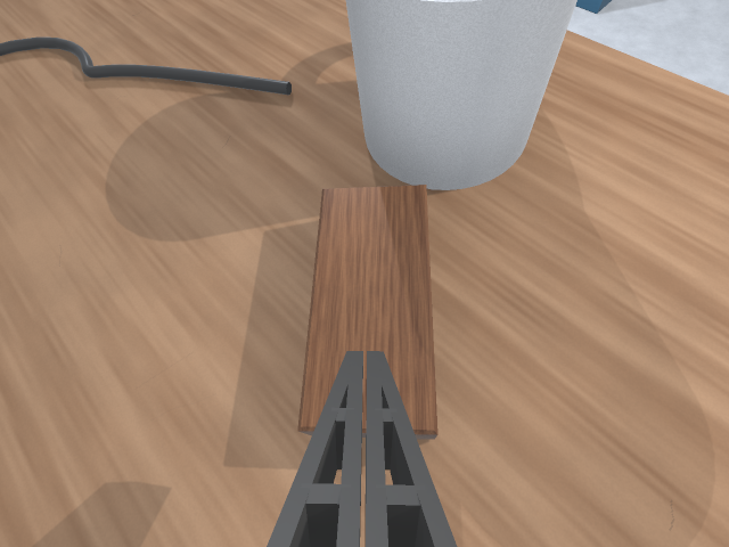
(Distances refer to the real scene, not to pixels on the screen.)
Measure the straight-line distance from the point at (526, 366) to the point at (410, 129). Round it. 10 cm
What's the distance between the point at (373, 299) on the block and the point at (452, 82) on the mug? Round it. 8 cm
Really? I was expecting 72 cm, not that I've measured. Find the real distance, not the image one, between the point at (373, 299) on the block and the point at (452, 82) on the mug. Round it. 8 cm
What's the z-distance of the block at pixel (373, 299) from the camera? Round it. 13 cm
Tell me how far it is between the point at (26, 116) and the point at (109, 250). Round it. 13 cm
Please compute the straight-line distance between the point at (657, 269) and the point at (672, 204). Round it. 3 cm
